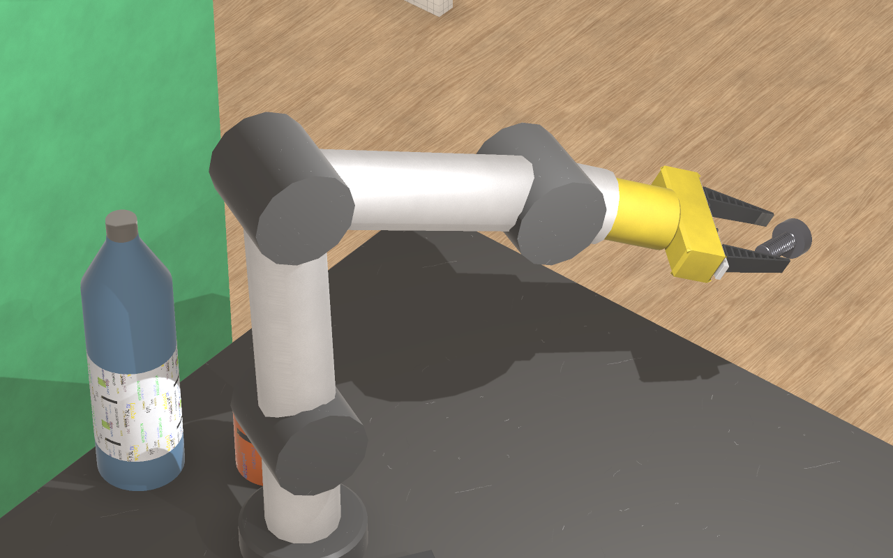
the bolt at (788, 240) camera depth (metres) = 3.31
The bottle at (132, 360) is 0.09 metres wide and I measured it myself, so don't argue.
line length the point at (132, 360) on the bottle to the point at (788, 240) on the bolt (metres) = 0.68
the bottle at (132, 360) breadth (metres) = 0.09
